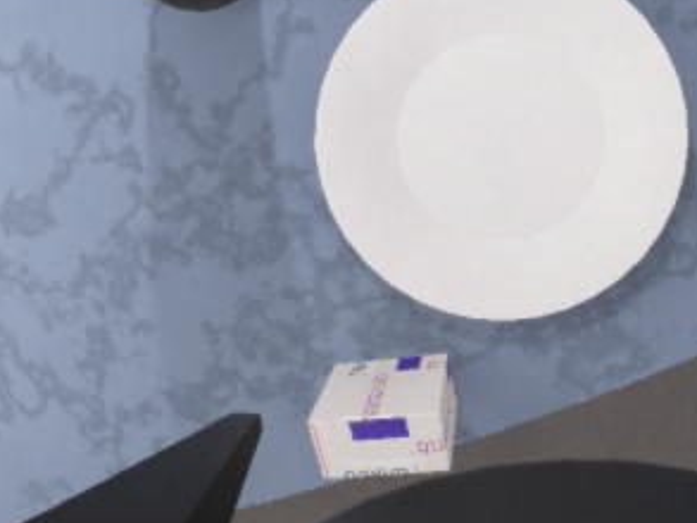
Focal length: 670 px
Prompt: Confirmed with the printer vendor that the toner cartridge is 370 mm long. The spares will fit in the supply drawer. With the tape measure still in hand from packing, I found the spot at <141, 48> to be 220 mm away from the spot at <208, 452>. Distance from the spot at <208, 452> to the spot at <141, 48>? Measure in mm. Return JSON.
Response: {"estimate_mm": 220}

